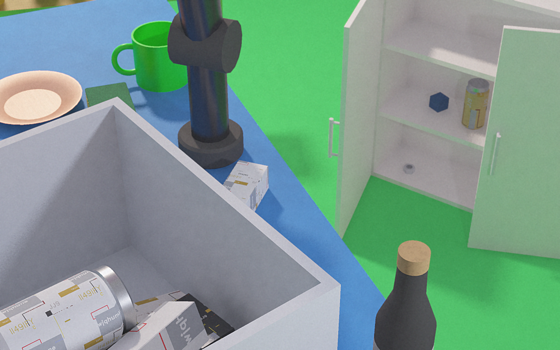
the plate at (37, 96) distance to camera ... 58.2 inches.
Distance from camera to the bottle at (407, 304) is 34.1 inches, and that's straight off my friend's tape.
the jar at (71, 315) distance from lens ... 33 inches.
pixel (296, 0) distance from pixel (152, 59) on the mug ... 96.9 inches.
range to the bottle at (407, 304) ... 34.1 inches.
